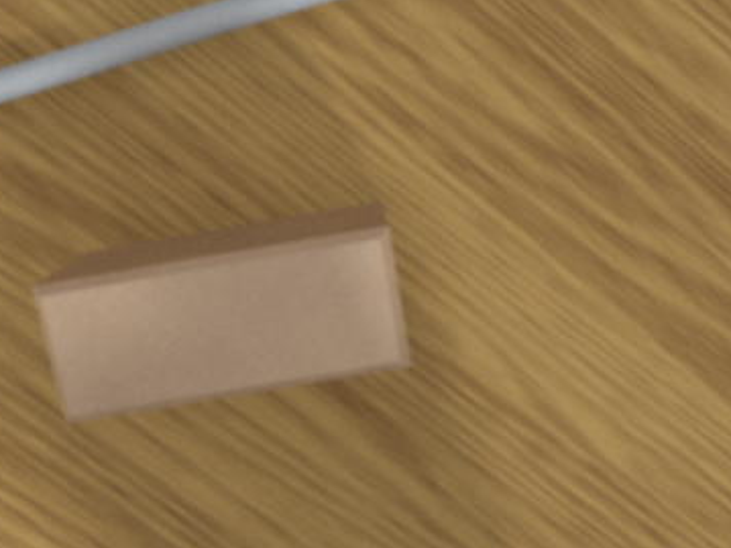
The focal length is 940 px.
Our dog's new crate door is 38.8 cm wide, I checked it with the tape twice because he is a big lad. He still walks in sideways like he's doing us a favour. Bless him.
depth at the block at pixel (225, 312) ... 13.7 cm
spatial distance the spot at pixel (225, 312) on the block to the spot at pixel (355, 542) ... 6.5 cm
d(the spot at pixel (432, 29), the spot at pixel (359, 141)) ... 2.2 cm
